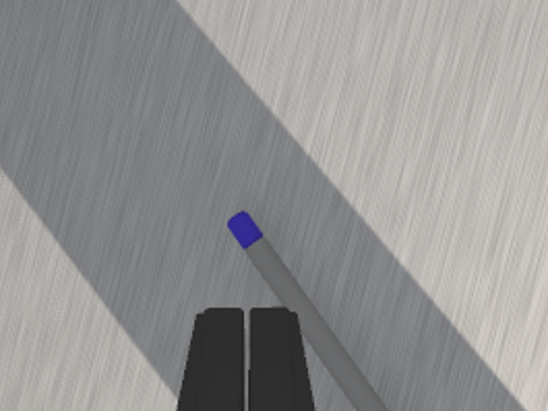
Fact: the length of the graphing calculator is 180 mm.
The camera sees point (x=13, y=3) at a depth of 303 mm.
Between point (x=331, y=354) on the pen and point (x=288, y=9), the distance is 109 mm.
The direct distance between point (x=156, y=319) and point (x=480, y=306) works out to 105 mm.
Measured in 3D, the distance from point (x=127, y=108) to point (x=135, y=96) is 5 mm.
